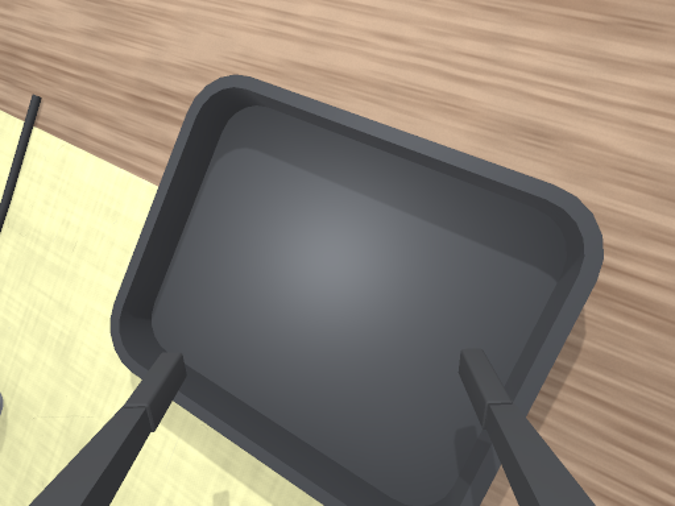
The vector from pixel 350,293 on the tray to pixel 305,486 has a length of 9.1 centimetres.
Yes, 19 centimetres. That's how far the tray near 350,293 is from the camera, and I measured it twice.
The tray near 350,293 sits 19 centimetres from the camera.
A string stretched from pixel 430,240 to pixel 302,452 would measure 12 centimetres.
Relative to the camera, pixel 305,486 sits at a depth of 17 centimetres.
